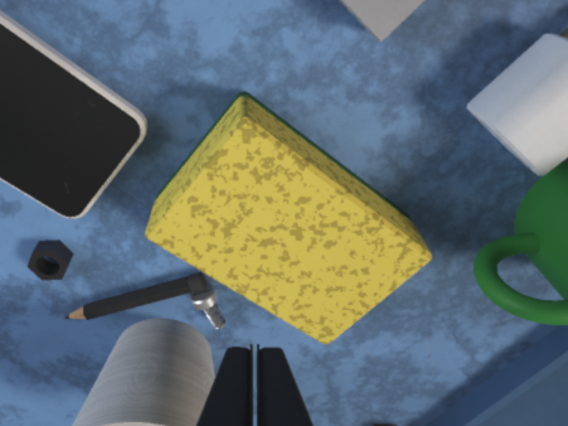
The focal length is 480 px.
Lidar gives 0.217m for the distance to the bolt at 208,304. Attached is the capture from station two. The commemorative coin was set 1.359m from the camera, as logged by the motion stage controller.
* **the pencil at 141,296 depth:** 0.218m.
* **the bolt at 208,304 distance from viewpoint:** 0.217m.
